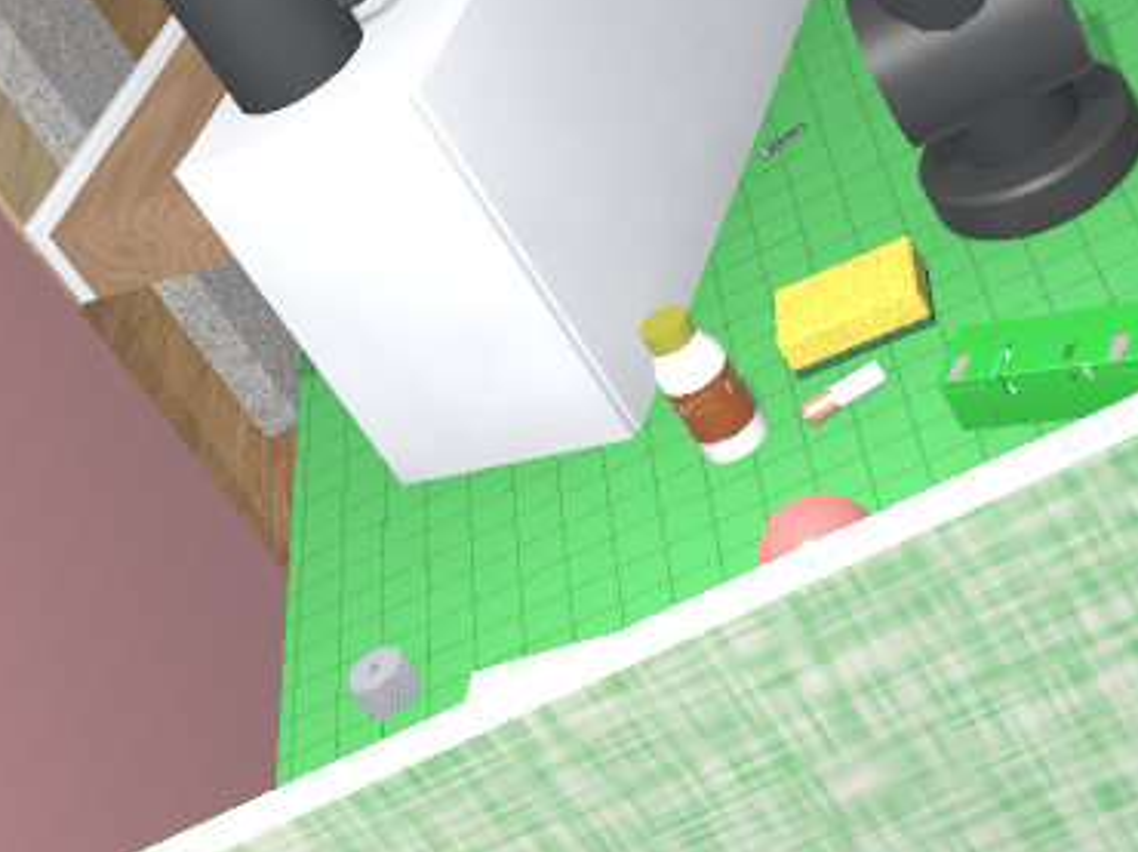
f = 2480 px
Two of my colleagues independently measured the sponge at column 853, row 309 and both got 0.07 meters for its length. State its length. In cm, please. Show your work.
Real span = 7.0 cm (given)
So the length is 7.0 cm.
